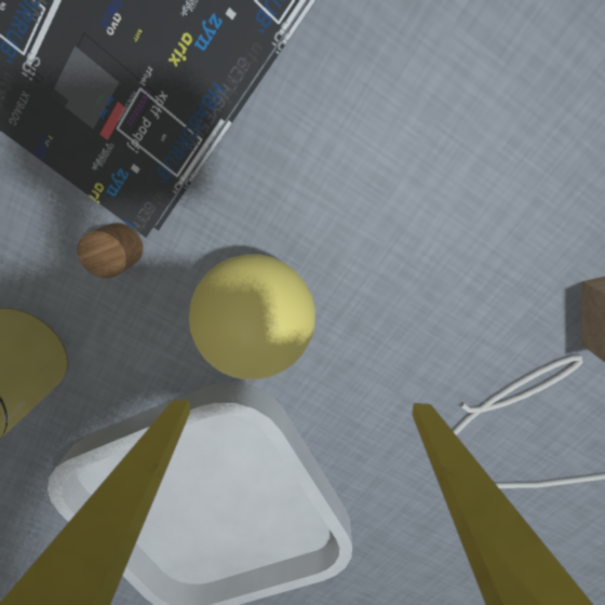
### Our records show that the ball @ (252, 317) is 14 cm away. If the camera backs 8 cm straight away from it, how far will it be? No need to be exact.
22 cm.

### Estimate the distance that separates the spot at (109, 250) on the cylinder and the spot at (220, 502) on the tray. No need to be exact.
About 17 cm.

